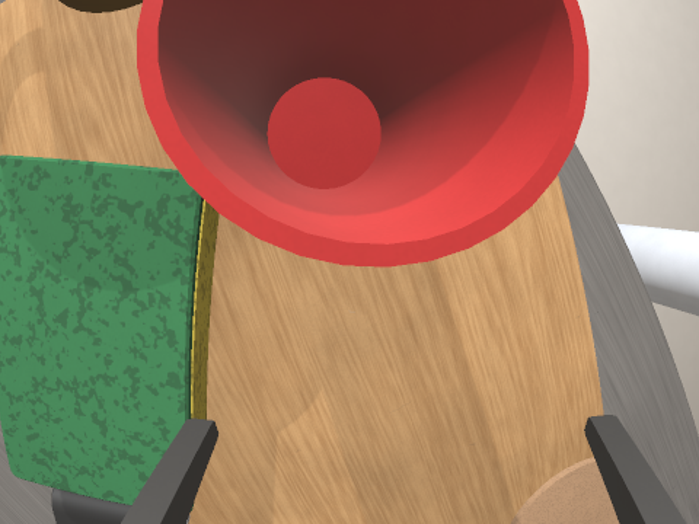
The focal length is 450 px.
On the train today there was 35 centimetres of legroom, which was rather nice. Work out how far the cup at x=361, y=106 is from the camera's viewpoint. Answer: 15.4 centimetres, roughly.
